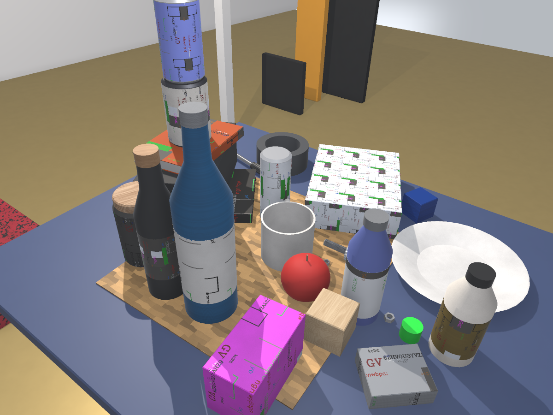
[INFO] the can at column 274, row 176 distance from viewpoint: 72.7 cm
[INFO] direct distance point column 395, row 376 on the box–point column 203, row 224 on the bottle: 28.8 cm
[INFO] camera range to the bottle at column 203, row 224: 51 cm
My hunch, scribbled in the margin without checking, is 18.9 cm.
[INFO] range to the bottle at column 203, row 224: 51 cm
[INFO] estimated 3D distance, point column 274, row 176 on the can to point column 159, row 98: 272.6 cm
